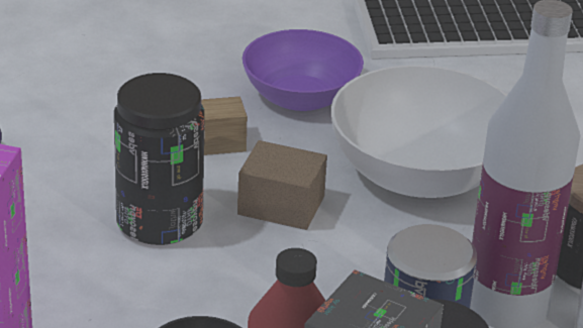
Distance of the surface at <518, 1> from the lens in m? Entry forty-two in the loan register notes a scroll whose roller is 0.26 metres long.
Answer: 1.89 metres, roughly.
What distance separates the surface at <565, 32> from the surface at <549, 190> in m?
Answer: My estimate is 0.14 metres.
